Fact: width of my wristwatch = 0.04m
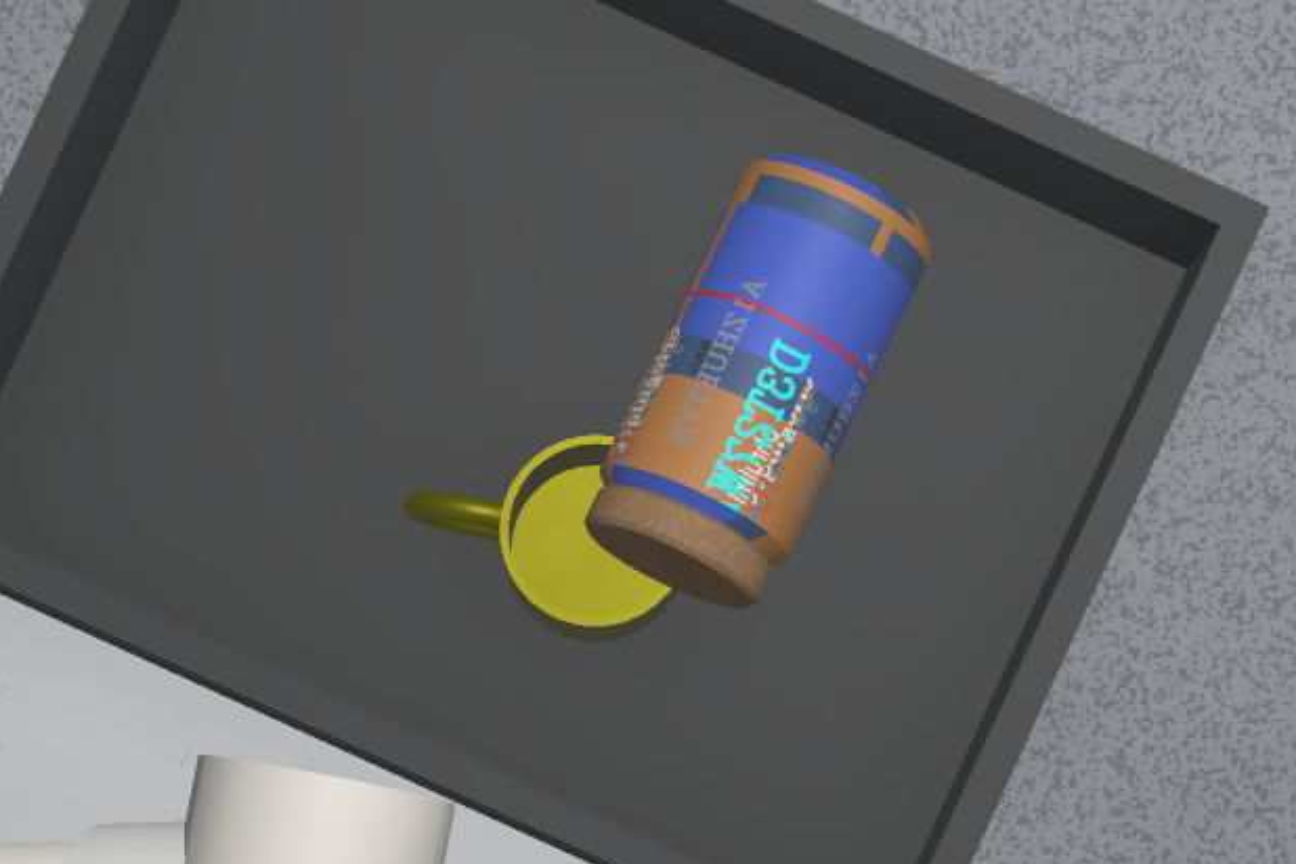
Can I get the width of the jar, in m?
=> 0.07
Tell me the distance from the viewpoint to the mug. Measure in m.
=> 2.16
